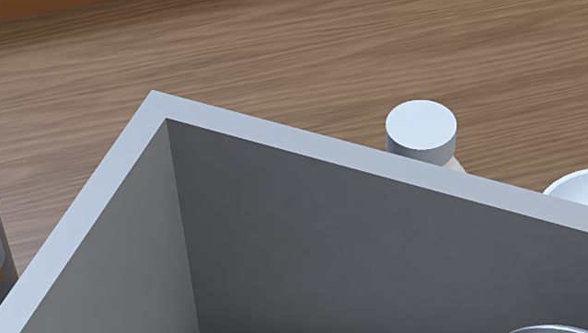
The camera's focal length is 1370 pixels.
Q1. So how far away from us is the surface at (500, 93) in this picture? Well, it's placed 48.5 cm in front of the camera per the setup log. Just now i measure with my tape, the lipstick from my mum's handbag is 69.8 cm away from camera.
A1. 48.5 cm

